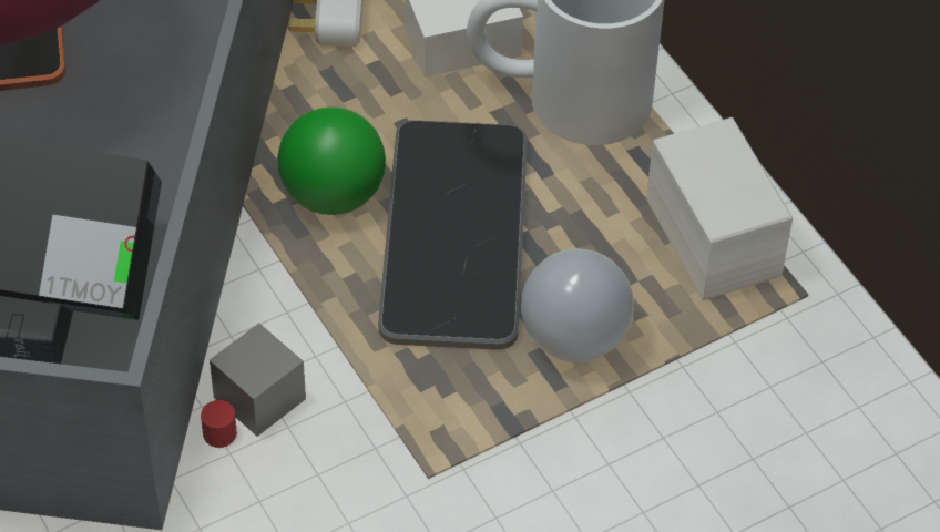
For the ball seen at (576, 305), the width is 6 cm.
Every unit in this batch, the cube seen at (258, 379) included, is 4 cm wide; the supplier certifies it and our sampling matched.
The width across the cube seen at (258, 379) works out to 4 cm.
